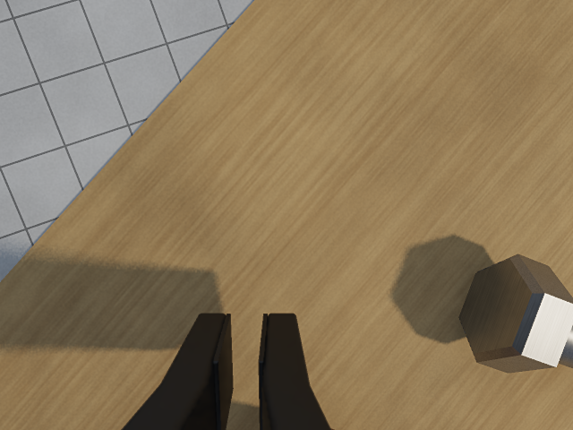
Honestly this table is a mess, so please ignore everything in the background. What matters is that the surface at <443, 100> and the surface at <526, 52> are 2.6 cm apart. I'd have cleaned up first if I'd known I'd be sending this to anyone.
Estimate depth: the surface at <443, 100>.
Approx. 10.7 cm
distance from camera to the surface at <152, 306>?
Approx. 10 cm
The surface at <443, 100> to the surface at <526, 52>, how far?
2.6 cm
